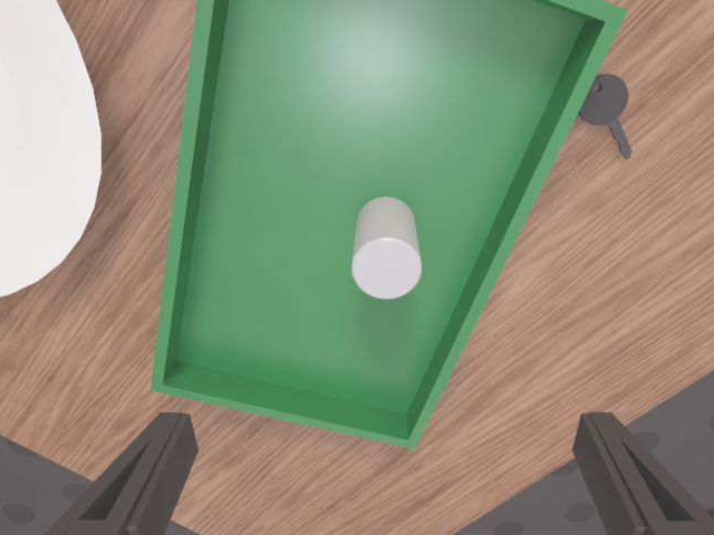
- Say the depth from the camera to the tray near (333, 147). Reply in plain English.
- The depth is 256 mm.
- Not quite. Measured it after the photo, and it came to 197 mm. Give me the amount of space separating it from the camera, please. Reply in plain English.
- That's 197 mm.
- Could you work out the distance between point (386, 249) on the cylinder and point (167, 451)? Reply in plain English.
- Straight line: 105 mm.
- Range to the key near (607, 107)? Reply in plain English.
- 185 mm.
